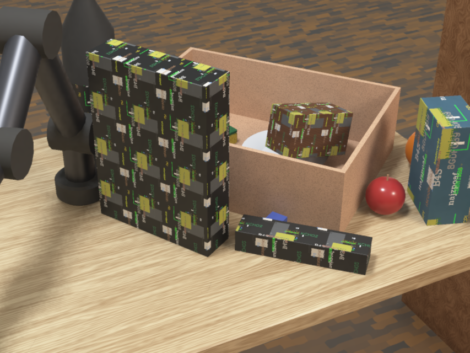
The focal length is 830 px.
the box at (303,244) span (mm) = 195
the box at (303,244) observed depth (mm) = 1180
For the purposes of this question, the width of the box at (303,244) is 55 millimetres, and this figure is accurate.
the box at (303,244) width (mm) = 55
